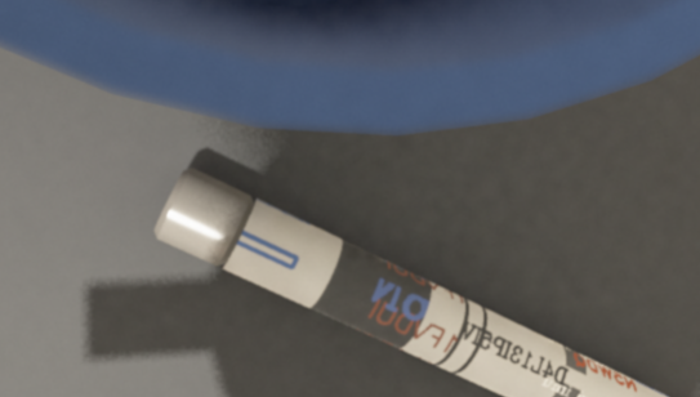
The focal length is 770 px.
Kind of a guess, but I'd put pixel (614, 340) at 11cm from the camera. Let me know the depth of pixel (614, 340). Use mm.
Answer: 148
